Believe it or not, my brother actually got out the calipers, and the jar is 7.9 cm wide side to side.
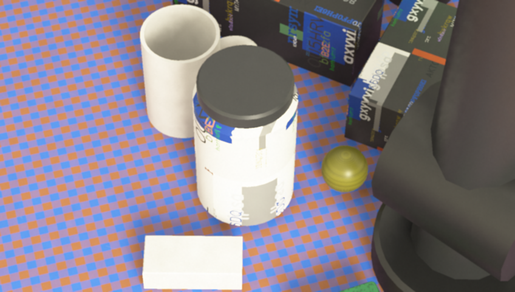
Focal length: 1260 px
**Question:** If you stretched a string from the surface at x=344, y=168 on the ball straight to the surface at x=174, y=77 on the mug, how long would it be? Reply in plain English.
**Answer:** Taking depth into account, the surface at x=344, y=168 on the ball and the surface at x=174, y=77 on the mug are 16 cm apart.

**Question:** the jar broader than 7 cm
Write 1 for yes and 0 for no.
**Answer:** 1

